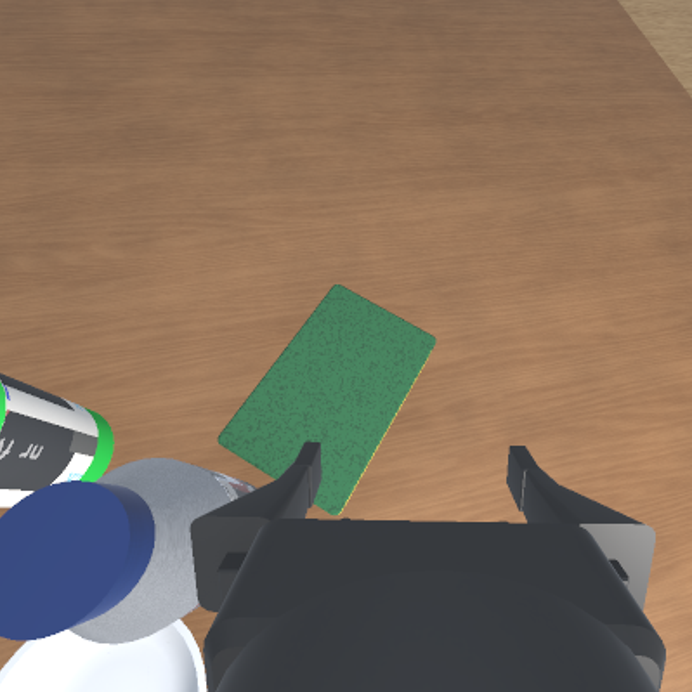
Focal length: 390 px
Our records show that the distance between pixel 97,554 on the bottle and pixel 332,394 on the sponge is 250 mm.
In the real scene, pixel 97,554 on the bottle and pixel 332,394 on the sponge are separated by 250 mm, point to point.
